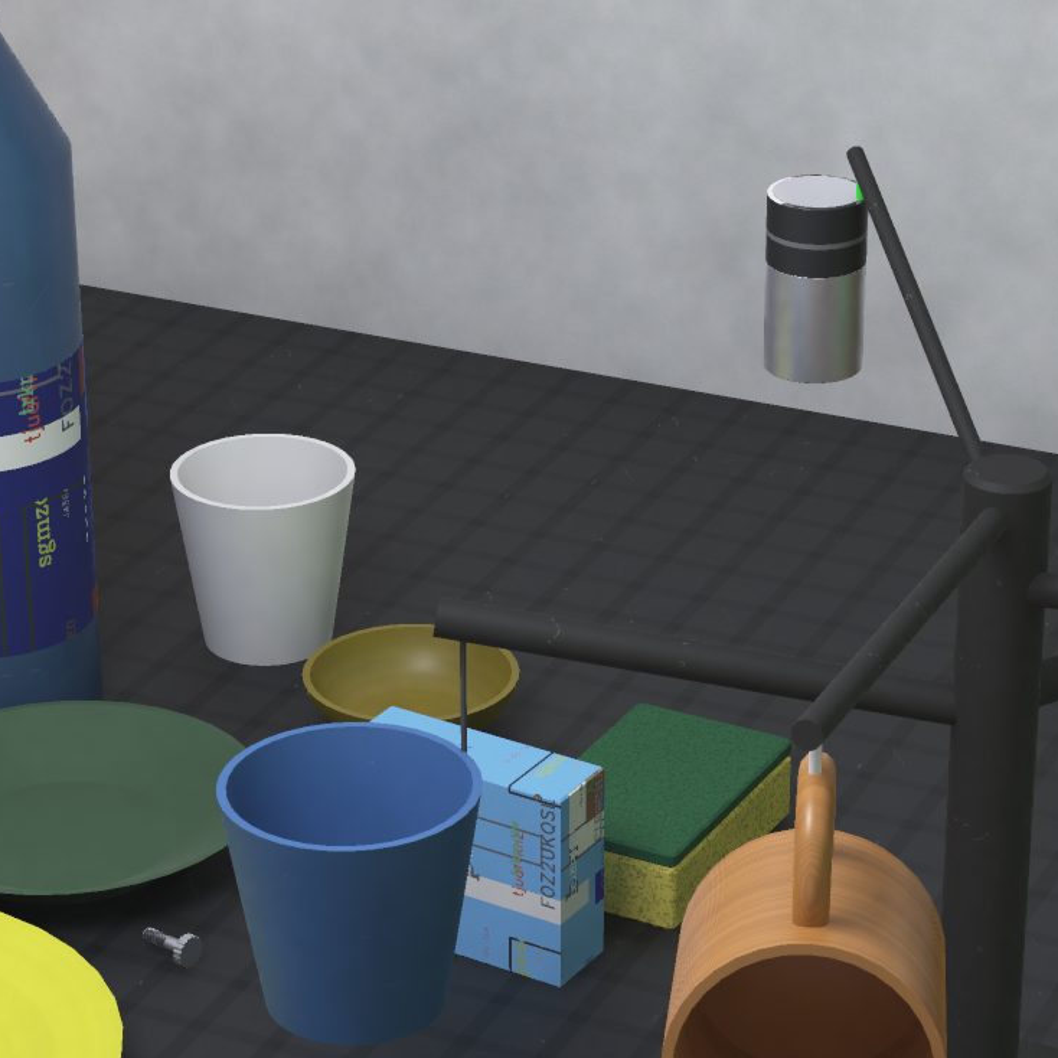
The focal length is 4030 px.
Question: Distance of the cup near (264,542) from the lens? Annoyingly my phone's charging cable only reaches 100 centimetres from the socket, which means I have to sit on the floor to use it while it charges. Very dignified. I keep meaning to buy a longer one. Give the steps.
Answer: Actual span: about 6.4 cm
Endpoints: (186, 549), (343, 549)
Span in the image = 343 - 186 = 157 px
Distance = focal length * actual span / span in the image = 4030 * 6.4 / 157 = 164.3 cm
